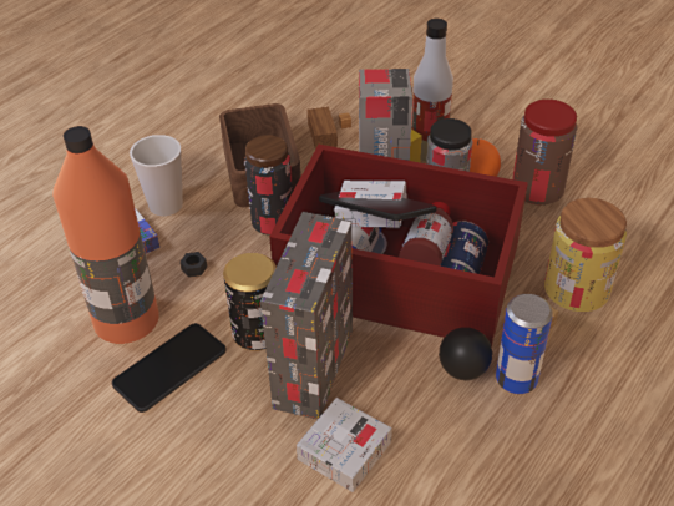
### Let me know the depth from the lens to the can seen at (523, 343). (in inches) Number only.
42.6

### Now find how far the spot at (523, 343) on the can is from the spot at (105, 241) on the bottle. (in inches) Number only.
19.9

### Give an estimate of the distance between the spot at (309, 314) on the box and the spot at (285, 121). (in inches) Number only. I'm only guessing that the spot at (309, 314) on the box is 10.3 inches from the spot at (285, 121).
21.1

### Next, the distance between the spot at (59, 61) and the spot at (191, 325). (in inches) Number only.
28.5

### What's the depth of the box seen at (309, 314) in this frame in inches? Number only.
39.3

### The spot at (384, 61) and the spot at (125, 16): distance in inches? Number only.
20.8

